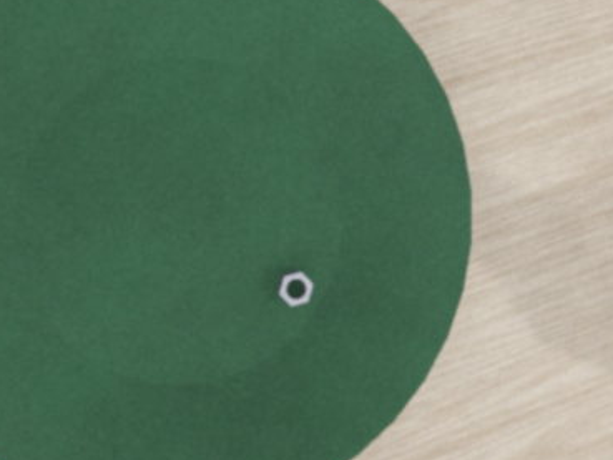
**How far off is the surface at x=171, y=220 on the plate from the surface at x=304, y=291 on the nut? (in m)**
Somewhere around 0.064 metres.

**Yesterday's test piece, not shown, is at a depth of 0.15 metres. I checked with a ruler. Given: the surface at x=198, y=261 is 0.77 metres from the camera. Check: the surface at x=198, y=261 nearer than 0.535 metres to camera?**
no

